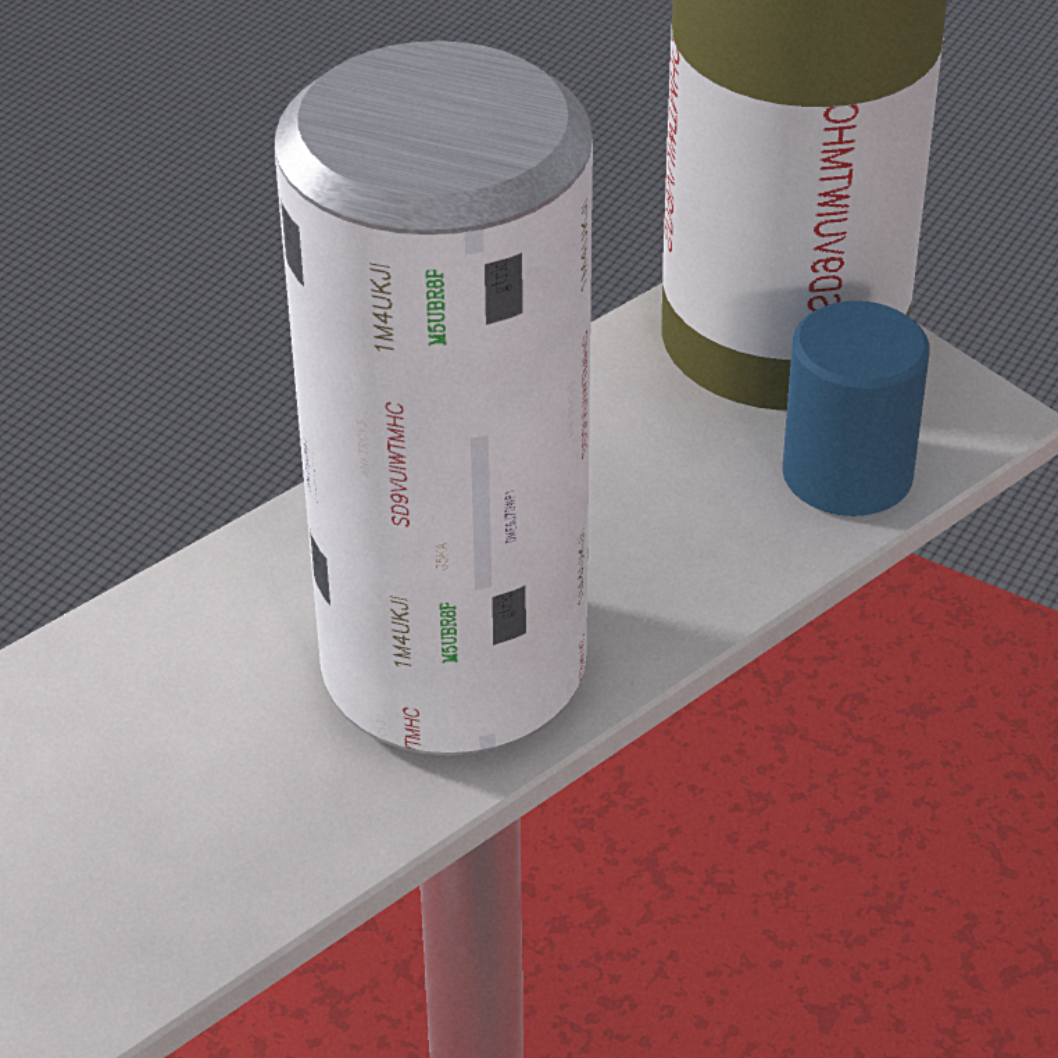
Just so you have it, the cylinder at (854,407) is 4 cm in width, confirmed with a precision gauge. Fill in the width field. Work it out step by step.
Real size ~ 4.0 cm (given)
No estimate is needed, so the answer is 4.0 cm.
